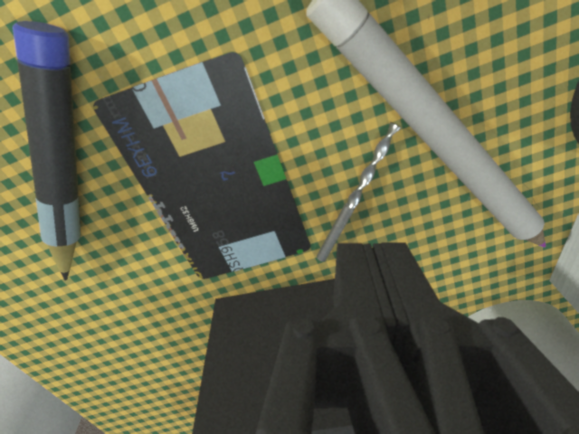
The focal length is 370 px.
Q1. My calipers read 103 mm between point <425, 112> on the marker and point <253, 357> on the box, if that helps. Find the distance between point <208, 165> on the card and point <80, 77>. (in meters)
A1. 0.046 meters

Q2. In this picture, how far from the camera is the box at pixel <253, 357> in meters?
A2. 0.138 meters.

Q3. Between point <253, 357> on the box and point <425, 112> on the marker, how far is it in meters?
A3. You said it's 0.103 meters.

